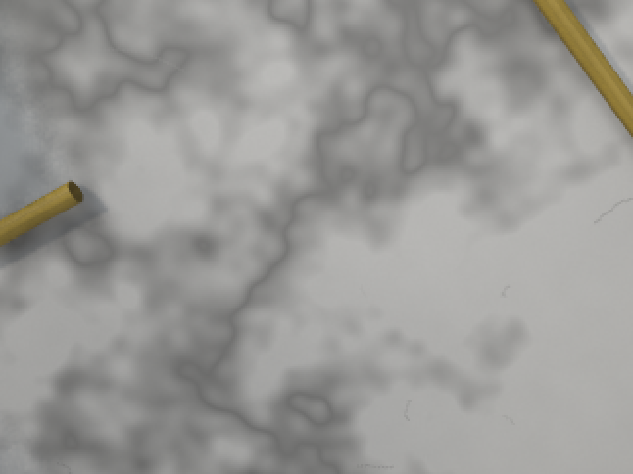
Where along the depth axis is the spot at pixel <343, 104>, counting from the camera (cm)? 17.9
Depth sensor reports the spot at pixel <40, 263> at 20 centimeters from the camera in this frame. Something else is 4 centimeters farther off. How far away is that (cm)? 24
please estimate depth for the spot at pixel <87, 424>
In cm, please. 20.9
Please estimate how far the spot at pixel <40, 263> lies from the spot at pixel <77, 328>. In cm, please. 1.8
